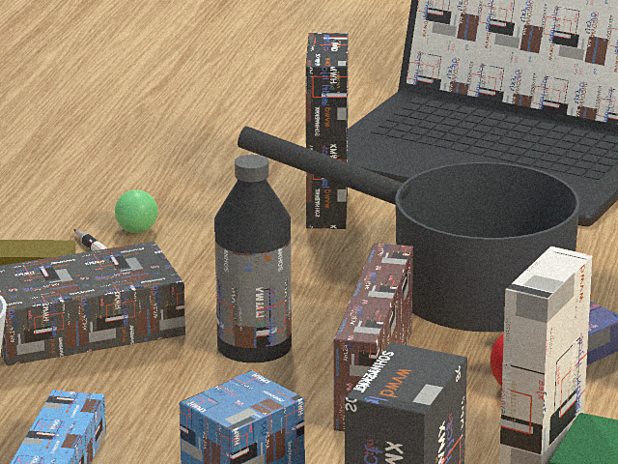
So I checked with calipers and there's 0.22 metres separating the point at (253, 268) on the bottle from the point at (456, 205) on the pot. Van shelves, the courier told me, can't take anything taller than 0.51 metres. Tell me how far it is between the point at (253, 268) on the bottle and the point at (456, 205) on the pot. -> 0.22 metres
